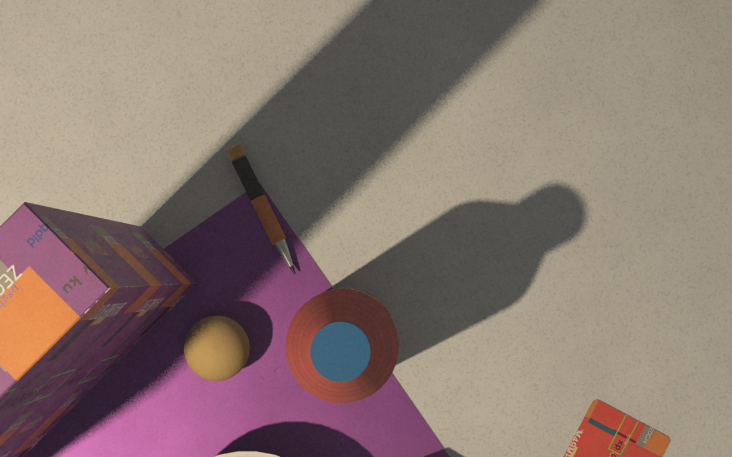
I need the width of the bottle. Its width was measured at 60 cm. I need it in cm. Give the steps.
60 cm can't be right, so I'll go by the picture.
Depth ≈ 73.6 cm
Endpoints: (291, 371), (392, 321)
Span in pixels = √((392 − 291)² + (371 − 321)²) = 113 px
Focal length ≈ 1380 px
Actual span = depth × span in pixels ÷ focal length = 73.6 × 113 ÷ 1380 = 6.0 cm
